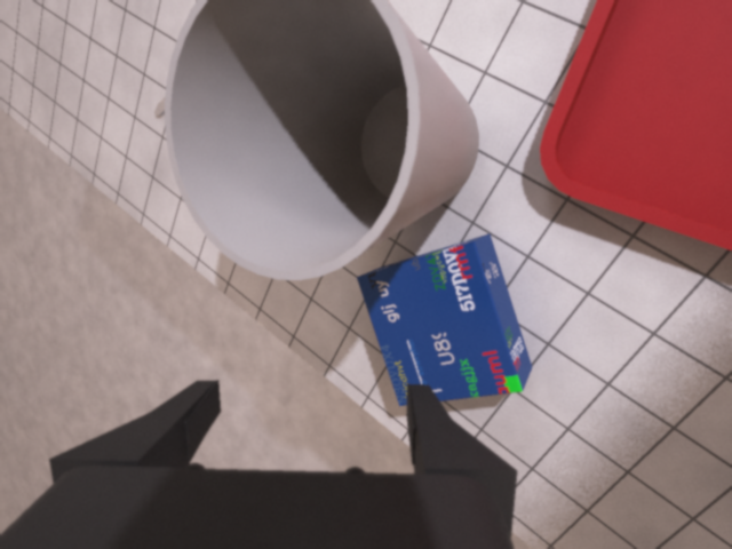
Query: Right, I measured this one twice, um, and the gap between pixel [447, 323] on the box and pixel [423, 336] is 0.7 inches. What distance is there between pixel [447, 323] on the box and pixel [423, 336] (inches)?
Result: The Euclidean distance from pixel [447, 323] on the box to pixel [423, 336] measures 0.7 inches.
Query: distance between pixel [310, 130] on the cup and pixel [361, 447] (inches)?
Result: A string stretched from pixel [310, 130] on the cup to pixel [361, 447] would measure 54.5 inches.
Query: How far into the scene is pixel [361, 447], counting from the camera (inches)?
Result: The z-distance from the camera to pixel [361, 447] is 58.2 inches.
